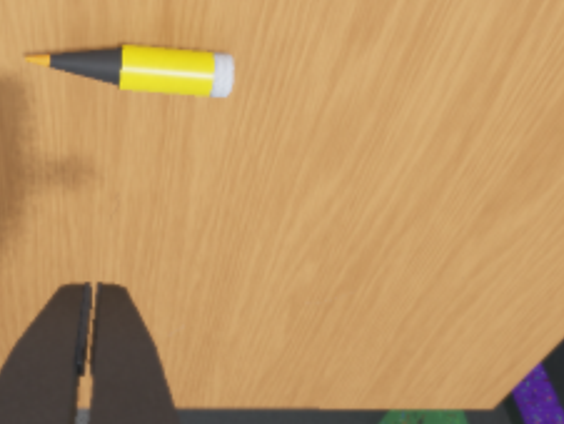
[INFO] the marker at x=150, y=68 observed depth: 26.2 cm
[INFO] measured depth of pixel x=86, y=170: 32.5 cm
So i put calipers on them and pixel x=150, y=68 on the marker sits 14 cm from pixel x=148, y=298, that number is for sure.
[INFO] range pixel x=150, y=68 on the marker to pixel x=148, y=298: 14 cm
